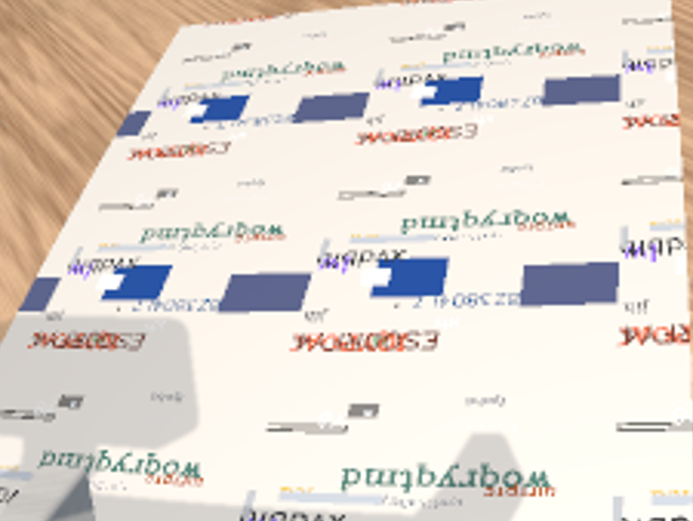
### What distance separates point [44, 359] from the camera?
around 30.6 cm

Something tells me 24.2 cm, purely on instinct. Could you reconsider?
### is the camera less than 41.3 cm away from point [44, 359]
yes

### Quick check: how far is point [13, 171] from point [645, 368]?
around 25.8 cm

